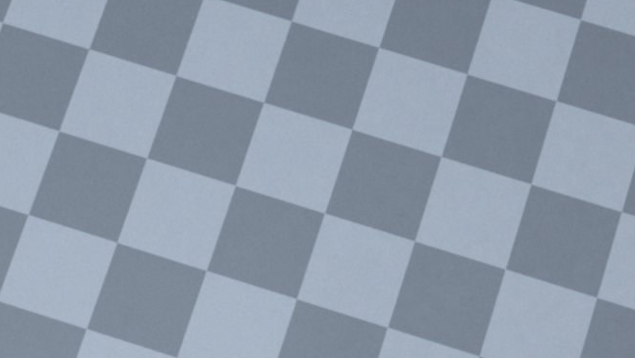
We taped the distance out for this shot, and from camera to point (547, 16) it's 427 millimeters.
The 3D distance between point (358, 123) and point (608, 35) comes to 48 millimeters.
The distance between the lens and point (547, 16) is 427 millimeters.
